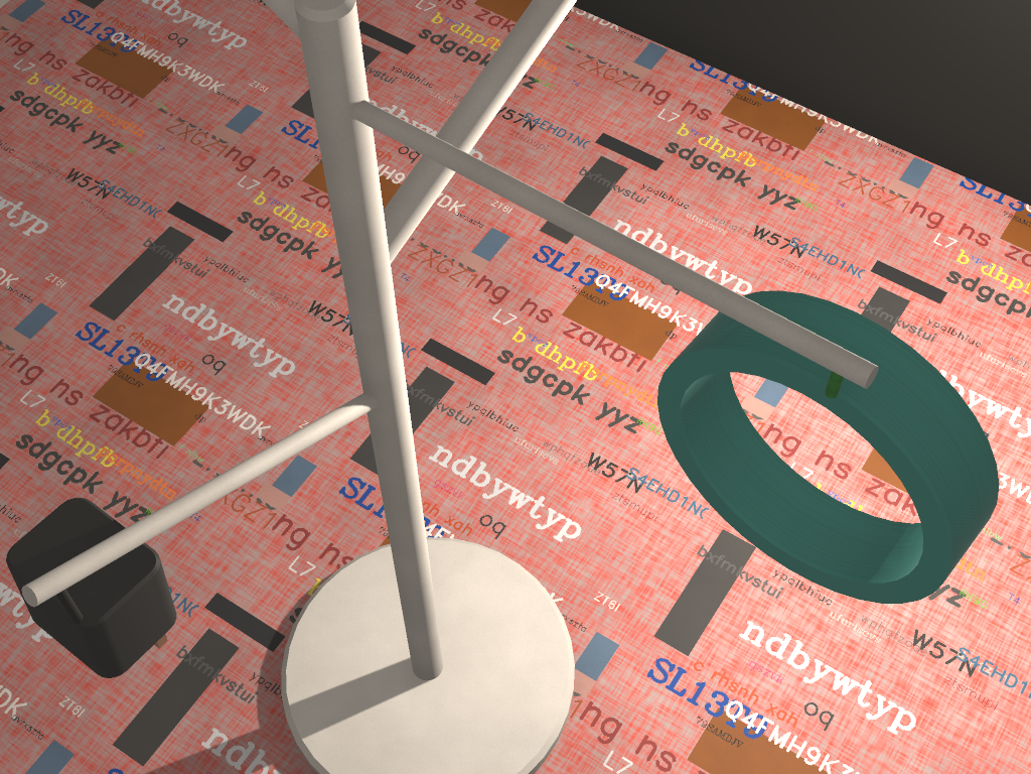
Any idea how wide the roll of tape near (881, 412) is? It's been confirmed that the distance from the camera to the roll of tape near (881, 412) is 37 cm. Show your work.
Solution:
Depth ≈ 37.0 cm (from the question)
Endpoints: (694, 339), (967, 549)
Span in pixels = √((967 - 694)² + (549 - 339)²) = 344 px
Focal length ≈ 1430 px
Physical span = depth · span in pixels / focal length = 37.0 · 344 / 1430 = 8.9 cm
